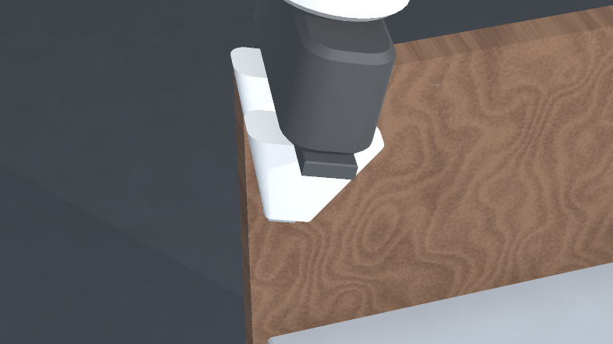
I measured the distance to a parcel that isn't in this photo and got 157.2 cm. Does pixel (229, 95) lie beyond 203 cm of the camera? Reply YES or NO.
YES.
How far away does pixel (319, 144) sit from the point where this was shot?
48.9 cm.
